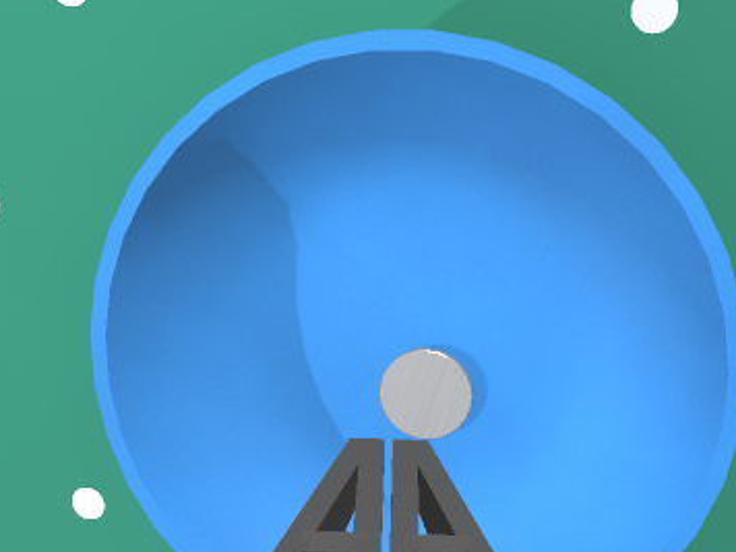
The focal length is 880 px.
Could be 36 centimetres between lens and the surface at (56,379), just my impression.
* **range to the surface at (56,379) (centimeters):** 20
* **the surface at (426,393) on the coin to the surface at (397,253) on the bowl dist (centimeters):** 3
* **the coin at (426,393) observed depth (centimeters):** 17
